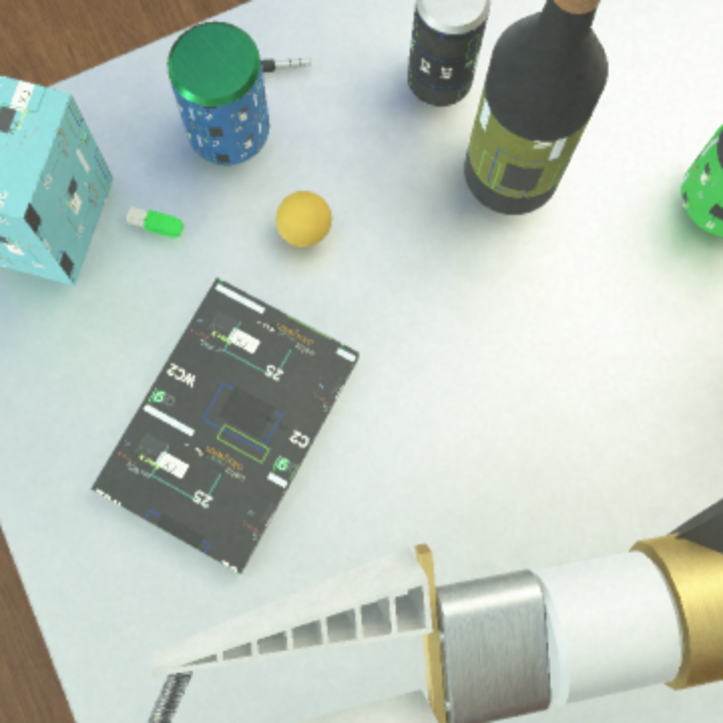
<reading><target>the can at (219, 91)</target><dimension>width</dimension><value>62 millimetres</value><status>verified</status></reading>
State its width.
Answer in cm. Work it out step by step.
True span = 6.2 cm (your figure)
Answer: 6.2 cm
